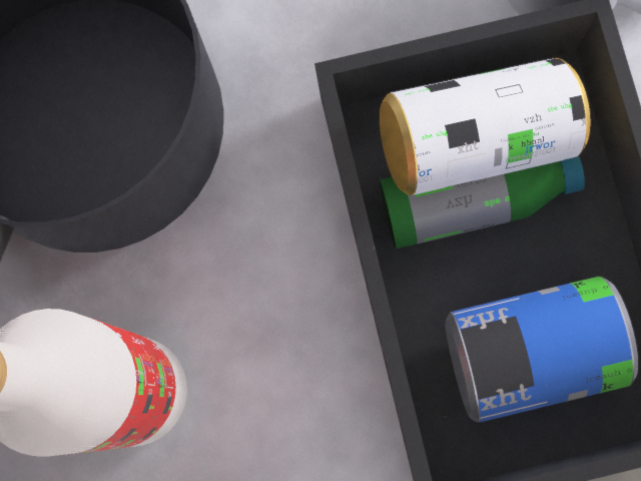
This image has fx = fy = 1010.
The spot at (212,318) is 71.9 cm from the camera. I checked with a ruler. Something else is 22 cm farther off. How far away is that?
93.9 cm
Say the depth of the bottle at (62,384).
48.9 cm
